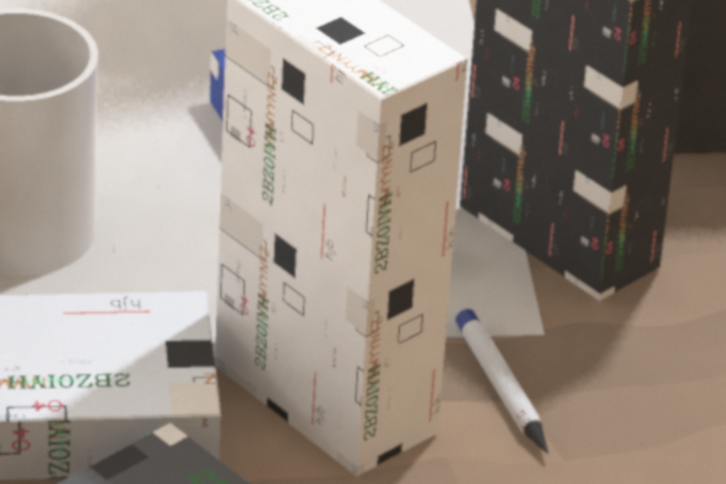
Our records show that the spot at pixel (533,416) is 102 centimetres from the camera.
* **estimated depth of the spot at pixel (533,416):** 102 centimetres
